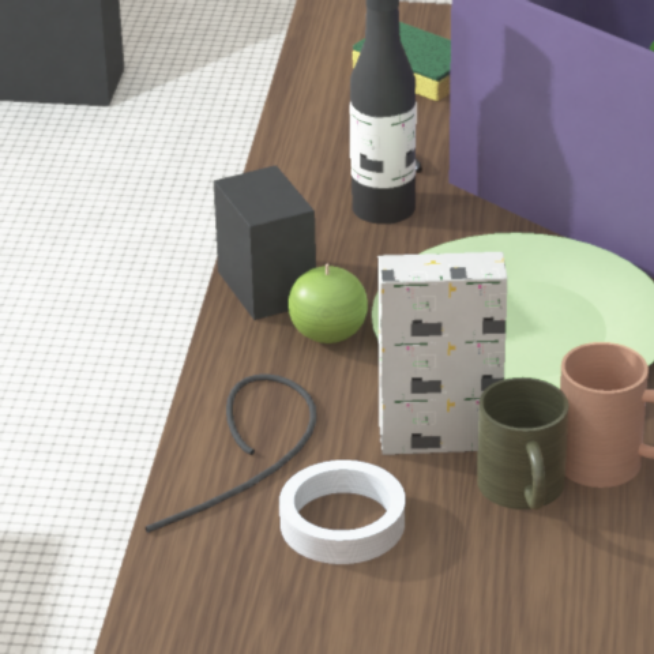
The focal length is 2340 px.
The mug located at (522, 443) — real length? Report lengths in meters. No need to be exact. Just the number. 0.1
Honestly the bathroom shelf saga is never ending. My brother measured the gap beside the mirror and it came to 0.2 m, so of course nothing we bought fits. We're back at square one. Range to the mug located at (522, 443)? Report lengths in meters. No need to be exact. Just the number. 1.8
